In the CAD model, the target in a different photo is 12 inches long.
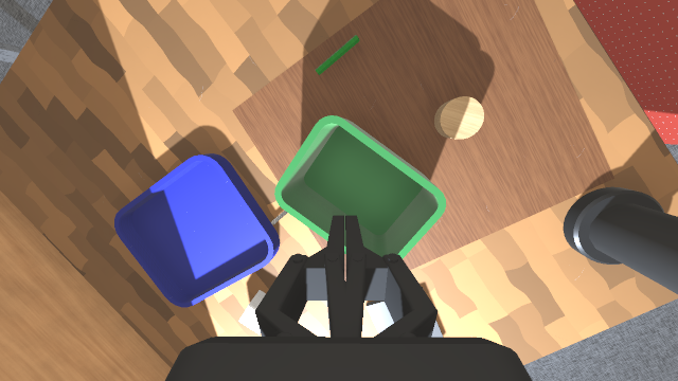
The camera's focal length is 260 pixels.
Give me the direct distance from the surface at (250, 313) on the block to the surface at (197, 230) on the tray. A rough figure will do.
About 6 inches
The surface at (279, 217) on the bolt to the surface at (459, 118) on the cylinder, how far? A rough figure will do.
About 10 inches
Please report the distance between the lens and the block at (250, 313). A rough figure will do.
About 14 inches
